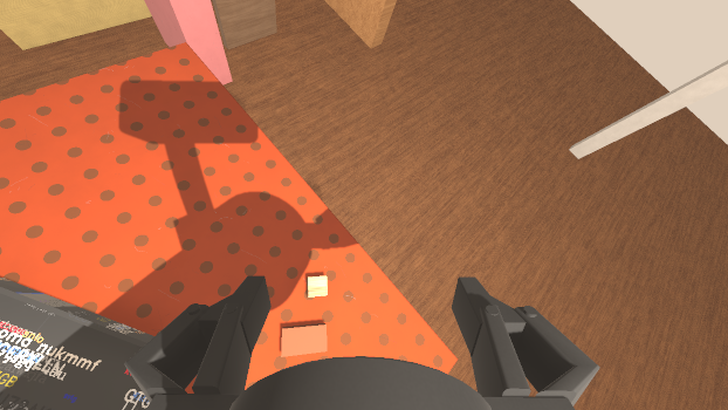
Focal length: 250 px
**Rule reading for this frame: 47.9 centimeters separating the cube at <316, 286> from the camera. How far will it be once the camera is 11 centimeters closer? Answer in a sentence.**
That would be 36.9 centimeters.

